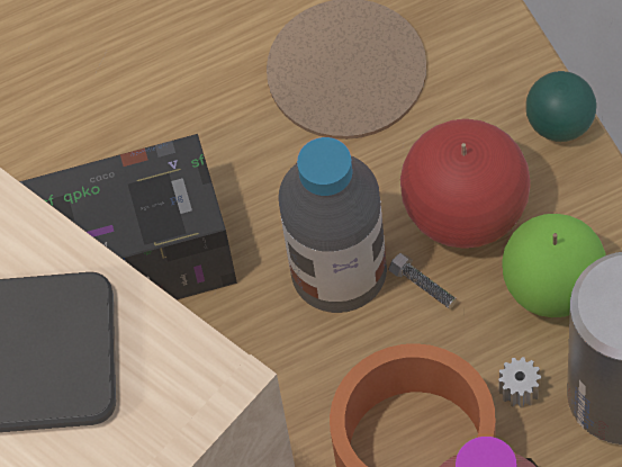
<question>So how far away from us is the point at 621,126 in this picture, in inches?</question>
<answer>93.4</answer>
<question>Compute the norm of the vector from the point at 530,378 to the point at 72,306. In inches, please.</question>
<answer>15.6</answer>
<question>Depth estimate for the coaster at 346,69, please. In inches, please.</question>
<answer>64.4</answer>
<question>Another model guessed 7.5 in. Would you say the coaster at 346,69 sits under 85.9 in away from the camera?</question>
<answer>yes</answer>
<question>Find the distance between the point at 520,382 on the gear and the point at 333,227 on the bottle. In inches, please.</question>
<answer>5.7</answer>
